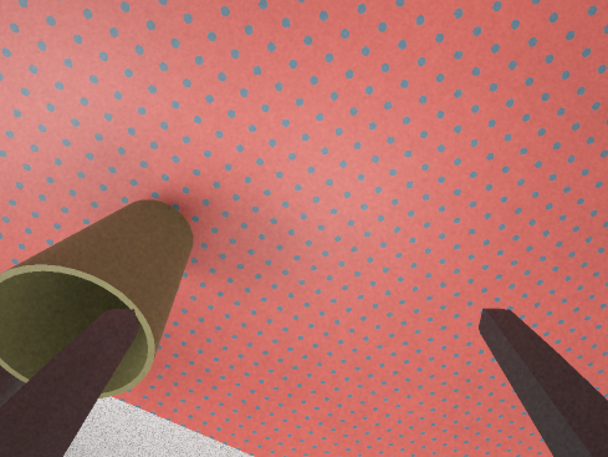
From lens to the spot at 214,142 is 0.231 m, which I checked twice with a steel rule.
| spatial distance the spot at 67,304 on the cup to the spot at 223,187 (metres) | 0.11 |
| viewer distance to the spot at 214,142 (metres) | 0.231 |
